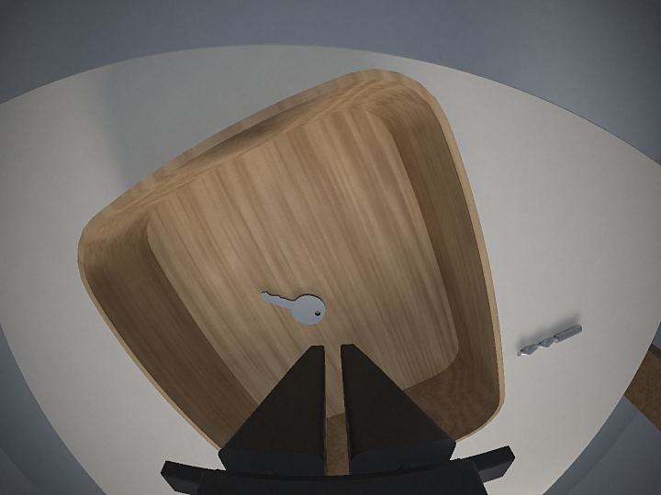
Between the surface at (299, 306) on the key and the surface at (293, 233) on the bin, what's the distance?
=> The distance is about 51 millimeters.
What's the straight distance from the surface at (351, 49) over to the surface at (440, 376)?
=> Roughly 262 millimeters.
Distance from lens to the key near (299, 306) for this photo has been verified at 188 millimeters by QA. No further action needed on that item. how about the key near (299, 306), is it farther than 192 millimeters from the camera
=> No.
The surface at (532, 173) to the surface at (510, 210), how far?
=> Straight line: 35 millimeters.
